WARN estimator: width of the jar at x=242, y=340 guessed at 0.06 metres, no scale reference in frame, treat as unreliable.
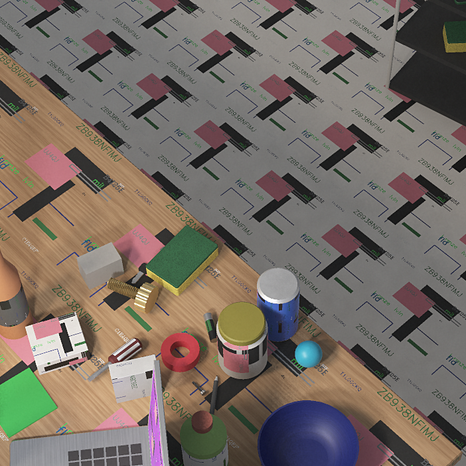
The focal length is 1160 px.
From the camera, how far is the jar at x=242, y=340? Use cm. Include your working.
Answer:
True size ≈ 7.5 cm
Edges: (217, 340), (267, 340)
Apparent size = 267 − 217 = 50 px
Distance from the camera = focal length × true size ÷ apparent size = 1160 × 7.5 ÷ 50 = 174.0 cm
